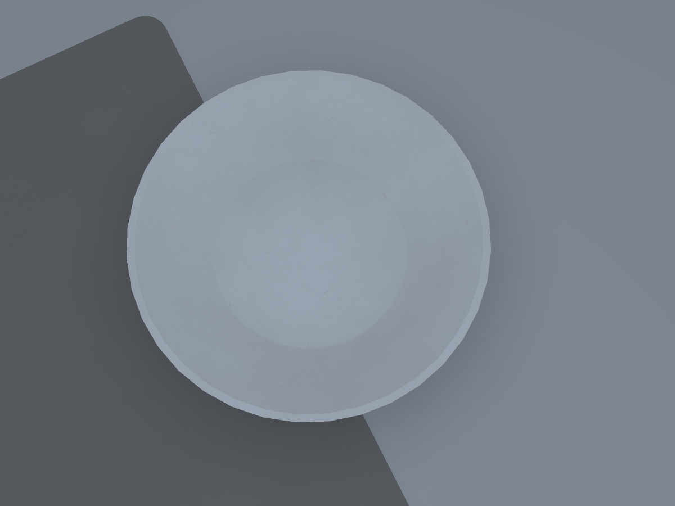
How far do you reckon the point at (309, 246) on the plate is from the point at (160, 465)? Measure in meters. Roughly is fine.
0.1 m
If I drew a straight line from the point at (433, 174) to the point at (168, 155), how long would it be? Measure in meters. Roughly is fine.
0.11 m
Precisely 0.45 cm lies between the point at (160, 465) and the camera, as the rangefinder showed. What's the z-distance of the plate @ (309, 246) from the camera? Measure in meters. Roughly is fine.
0.46 m
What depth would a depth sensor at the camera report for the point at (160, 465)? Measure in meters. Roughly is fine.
That 0.45 cm doesn't fit this picture. I'd estimate 0.45 m.
